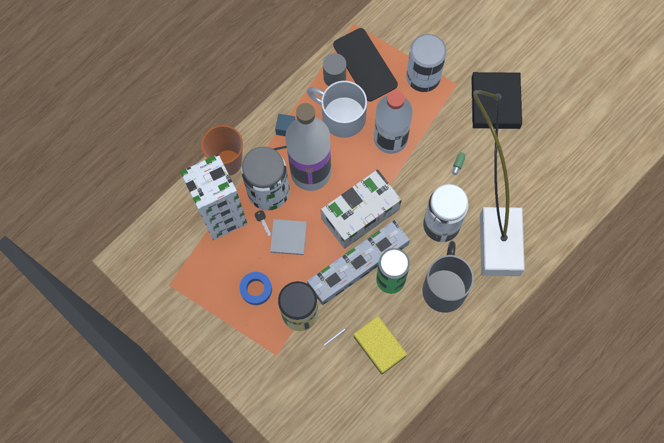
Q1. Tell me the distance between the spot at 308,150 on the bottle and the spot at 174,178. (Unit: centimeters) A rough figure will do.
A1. approximately 108 cm

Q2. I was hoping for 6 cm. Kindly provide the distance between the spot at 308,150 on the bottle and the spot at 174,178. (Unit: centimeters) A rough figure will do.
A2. approximately 108 cm

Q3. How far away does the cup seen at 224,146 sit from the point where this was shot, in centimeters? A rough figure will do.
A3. approximately 194 cm

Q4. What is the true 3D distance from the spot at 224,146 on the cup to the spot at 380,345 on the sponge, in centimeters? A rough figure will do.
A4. approximately 47 cm

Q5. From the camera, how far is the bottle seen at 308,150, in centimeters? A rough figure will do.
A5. approximately 174 cm

